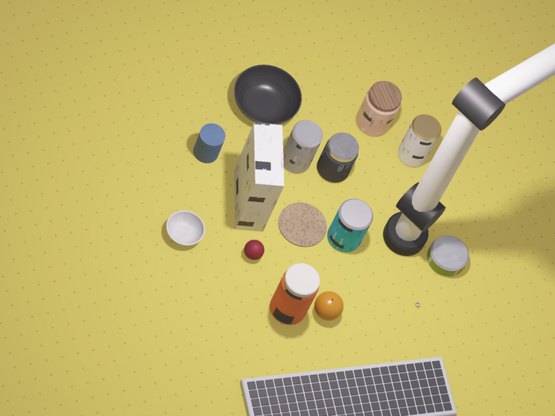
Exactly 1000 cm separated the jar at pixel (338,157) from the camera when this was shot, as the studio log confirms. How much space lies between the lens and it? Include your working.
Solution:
Distance = 1000.0 cm (as stated)
Answer: 1000.0 cm
